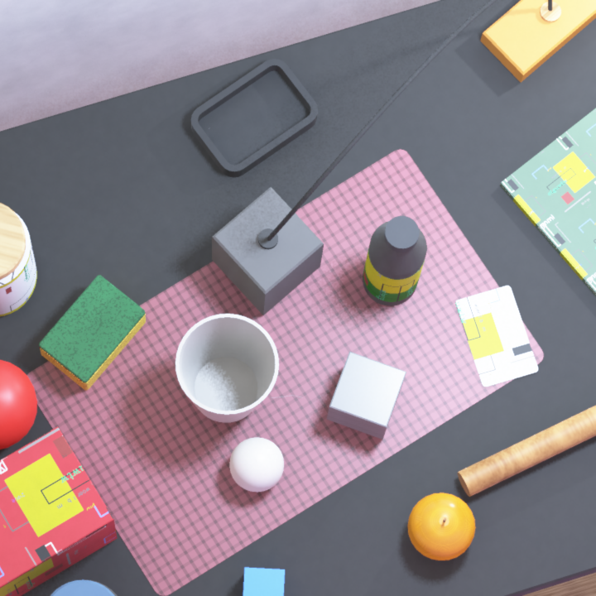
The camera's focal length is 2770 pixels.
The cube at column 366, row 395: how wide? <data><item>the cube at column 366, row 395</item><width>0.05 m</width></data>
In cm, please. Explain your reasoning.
Real size = 5.0 cm (given)
No estimate is needed, so the answer is 5.0 cm.
